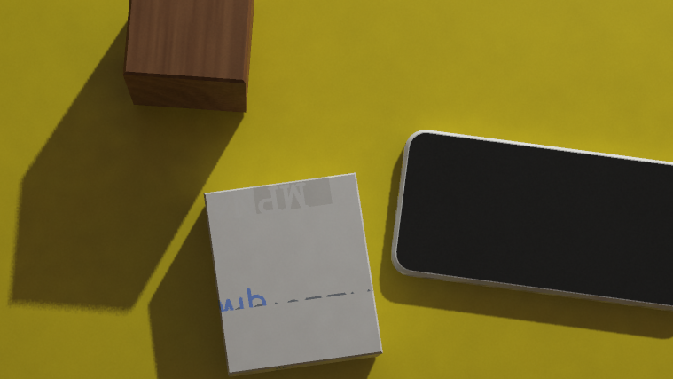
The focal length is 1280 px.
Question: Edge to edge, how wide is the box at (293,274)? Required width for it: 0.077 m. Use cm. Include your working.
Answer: Distance from the camera ~ 58.6 cm
Edges: (216, 285), (369, 264)
Apparent span = sqrt((369 - 216)**2 + (285 - 264)**2) = 154 px
Physical span = distance from the camera * apparent span / focal length = 58.6 * 154 / 1280 = 7.1 cm
